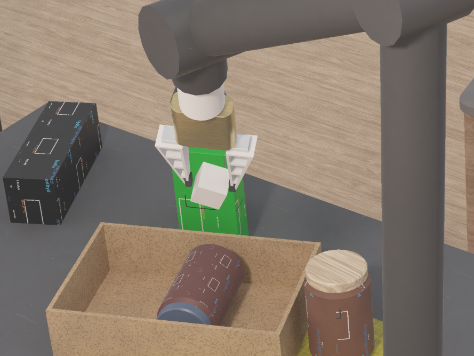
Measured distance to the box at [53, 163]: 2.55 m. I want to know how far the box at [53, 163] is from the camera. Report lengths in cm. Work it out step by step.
Distance from the camera ≈ 255.0 cm (as stated)
No estimate is needed, so the answer is 255.0 cm.
